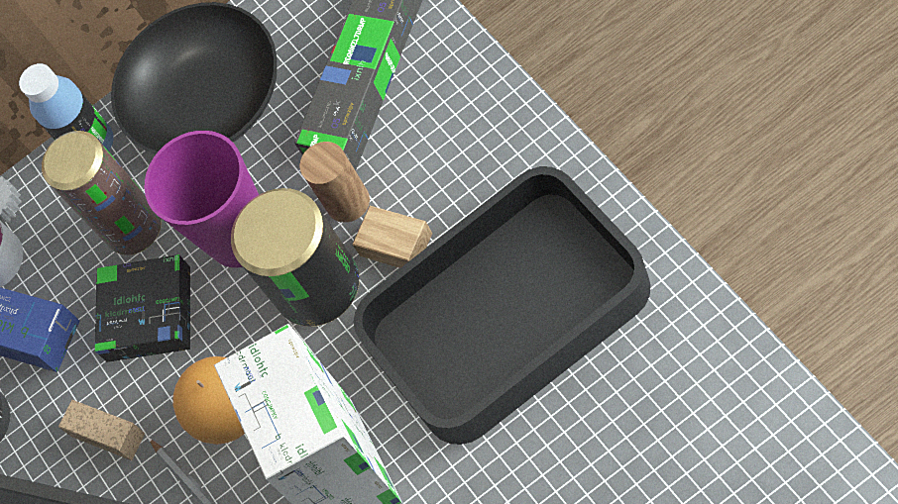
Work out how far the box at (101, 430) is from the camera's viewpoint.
1.41 metres
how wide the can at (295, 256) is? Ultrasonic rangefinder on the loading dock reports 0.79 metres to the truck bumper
0.07 metres
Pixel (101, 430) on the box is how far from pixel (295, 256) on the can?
0.23 metres
